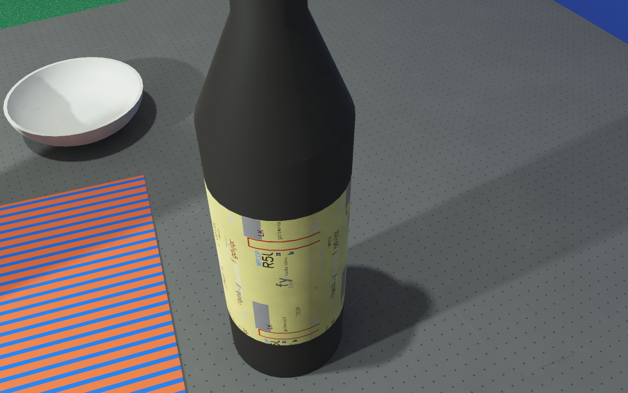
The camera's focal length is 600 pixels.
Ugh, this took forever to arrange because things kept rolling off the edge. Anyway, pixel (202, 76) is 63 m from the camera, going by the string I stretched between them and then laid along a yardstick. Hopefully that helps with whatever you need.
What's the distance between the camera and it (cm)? 63 m can't be right. It looks like about 63 centimeters.
